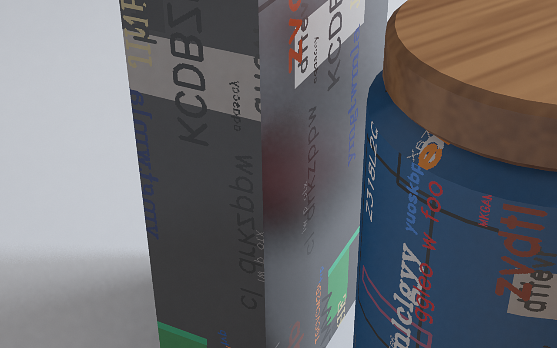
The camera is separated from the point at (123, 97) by 48.5 cm.
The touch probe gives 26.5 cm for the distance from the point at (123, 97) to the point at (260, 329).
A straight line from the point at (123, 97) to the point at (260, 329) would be 26.5 cm long.
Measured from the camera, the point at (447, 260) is 18.3 cm away.
